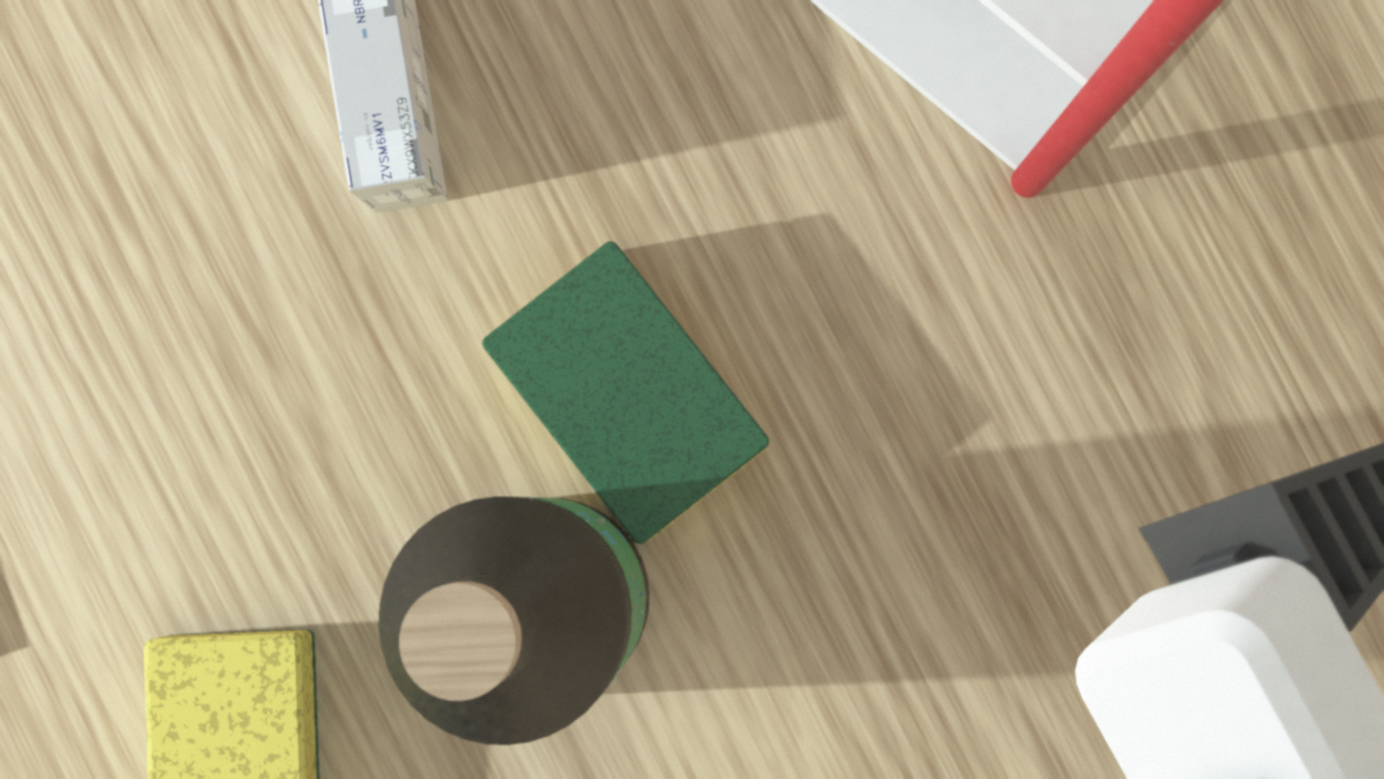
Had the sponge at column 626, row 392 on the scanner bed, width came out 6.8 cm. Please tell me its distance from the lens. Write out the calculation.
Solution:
Actual size: about 6.8 cm (as stated)
Endpoints: (559, 444), (692, 340)
Size in pixels = sqrt((692 - 559)^2 + (444 - 340)^2) = 169 px
Focal length: about 2390 px
Depth = focal length * actual size / size in pixels = 2390 * 6.8 / 169 = 96.2 cm
